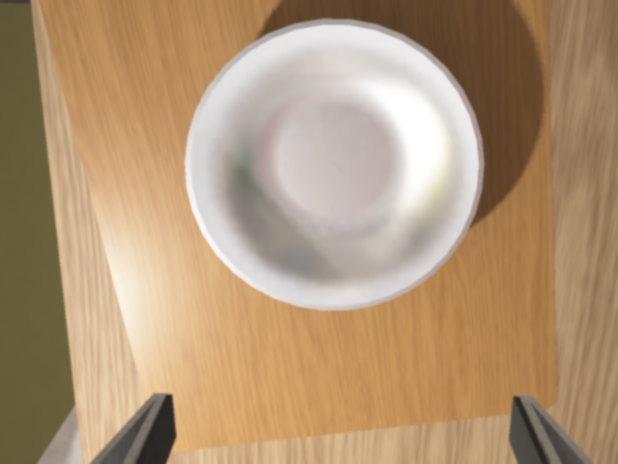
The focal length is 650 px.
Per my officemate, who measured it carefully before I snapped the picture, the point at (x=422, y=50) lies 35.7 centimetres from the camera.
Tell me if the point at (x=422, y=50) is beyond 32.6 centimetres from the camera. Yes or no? yes
